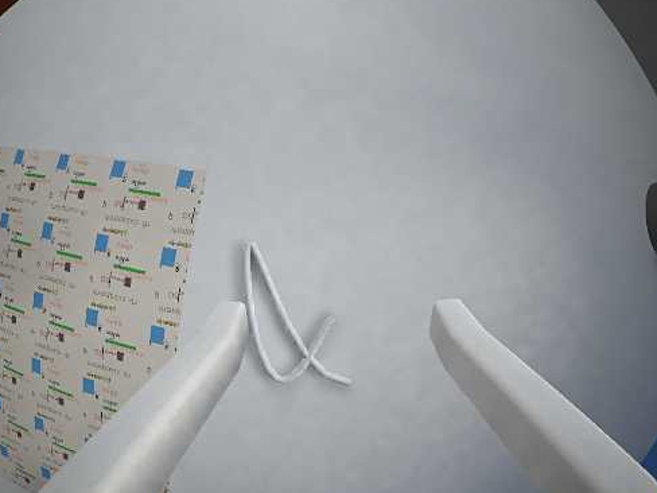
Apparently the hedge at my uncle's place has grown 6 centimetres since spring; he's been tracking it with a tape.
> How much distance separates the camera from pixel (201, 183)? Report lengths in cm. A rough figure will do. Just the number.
20
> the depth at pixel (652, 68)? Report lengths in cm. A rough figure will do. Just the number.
28
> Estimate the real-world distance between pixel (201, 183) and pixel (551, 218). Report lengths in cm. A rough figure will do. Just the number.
27
